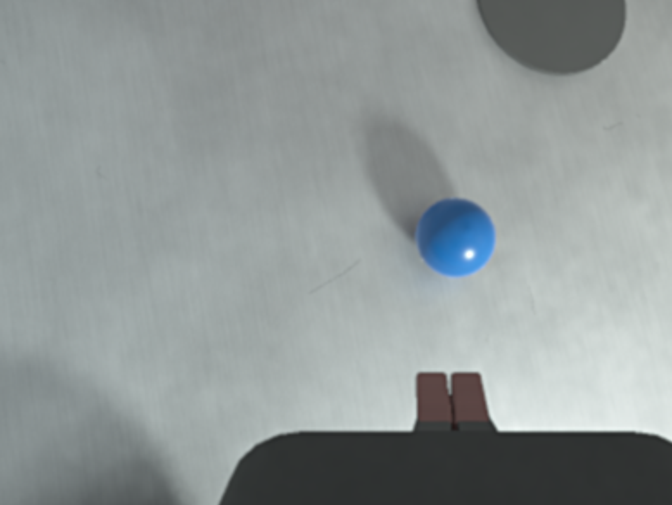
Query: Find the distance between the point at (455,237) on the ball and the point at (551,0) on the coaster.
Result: 170 mm.
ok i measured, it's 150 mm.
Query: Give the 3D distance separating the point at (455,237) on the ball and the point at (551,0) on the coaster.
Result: 150 mm.
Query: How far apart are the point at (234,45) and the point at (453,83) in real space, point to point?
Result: 106 mm.
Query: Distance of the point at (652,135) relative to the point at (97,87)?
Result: 271 mm.
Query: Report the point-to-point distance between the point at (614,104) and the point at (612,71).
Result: 19 mm.
